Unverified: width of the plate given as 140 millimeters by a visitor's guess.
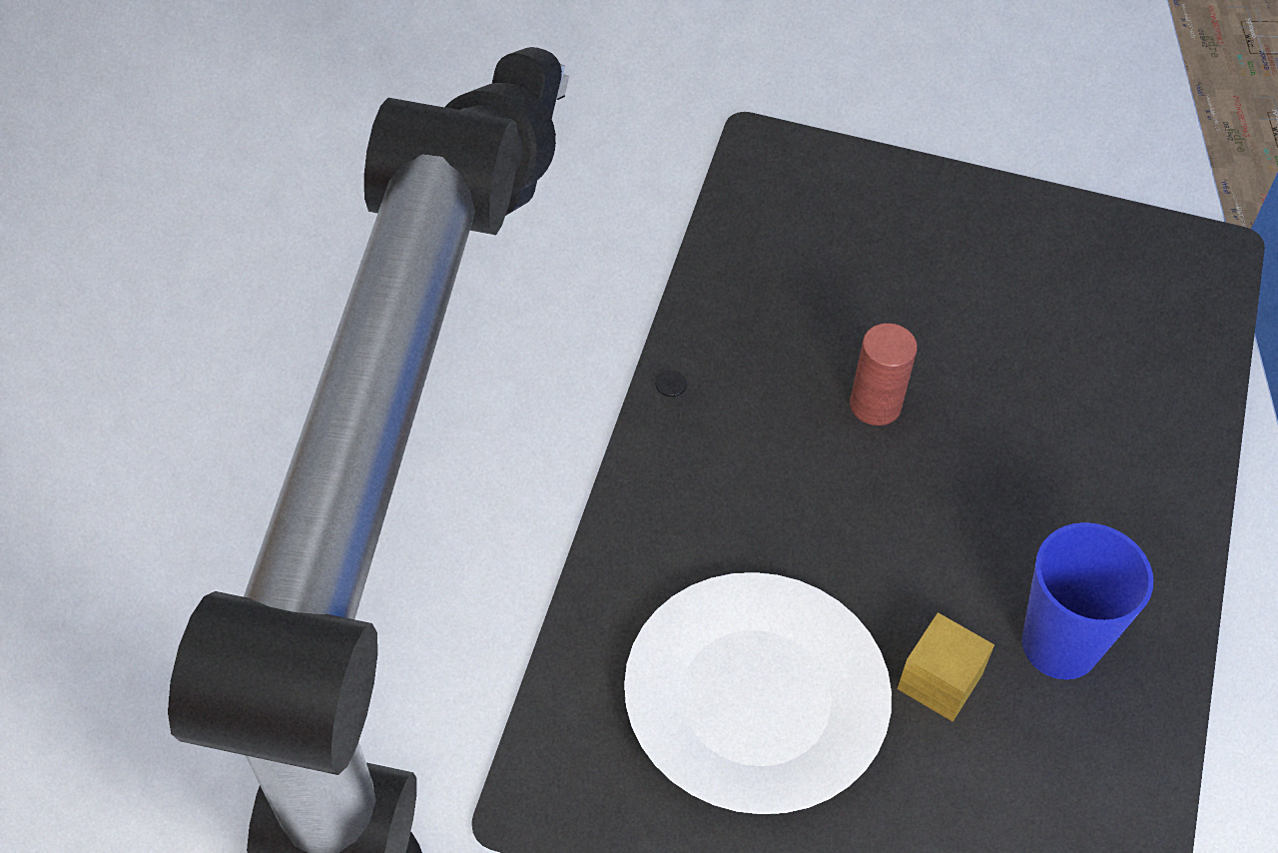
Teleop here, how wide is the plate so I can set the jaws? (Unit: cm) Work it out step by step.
Distance ~ 118.2 cm
Endpoints: (625, 678), (890, 707)
Apparent span = sqrt((890 - 625)**2 + (707 - 678)**2) = 267 px
Focal length ~ 1830 px
Physical span = distance * apparent span / focal length = 118.2 * 267 / 1830 = 17.2 cm
